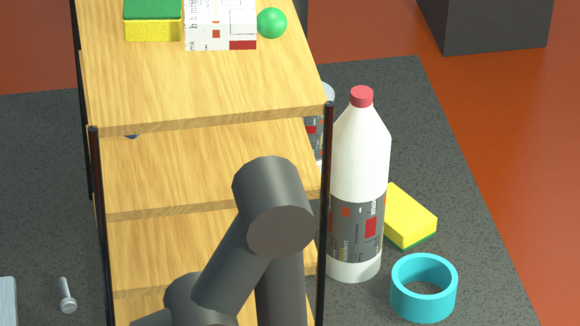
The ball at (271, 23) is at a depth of 1.66 meters.
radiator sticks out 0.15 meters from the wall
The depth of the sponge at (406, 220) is 2 meters.
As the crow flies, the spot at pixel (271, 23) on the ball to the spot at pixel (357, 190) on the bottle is 0.29 meters.
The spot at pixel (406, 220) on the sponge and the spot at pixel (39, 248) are 0.54 meters apart.
